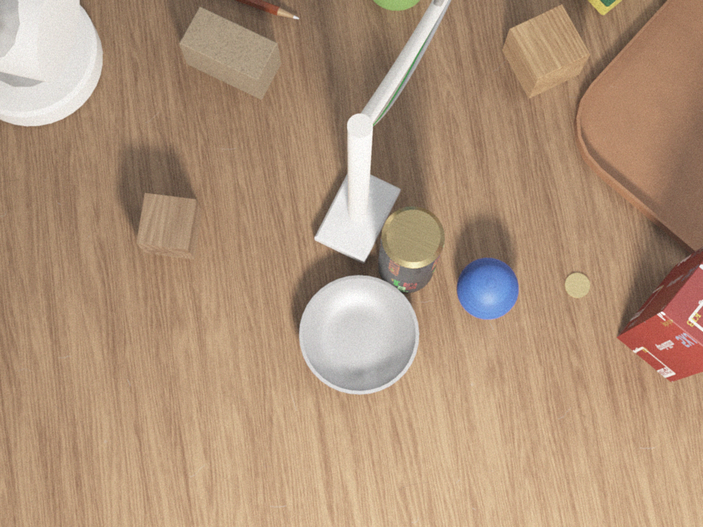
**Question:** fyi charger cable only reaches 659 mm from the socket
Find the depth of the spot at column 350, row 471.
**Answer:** about 1051 mm

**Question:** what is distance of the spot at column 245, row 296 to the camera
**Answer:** about 1082 mm

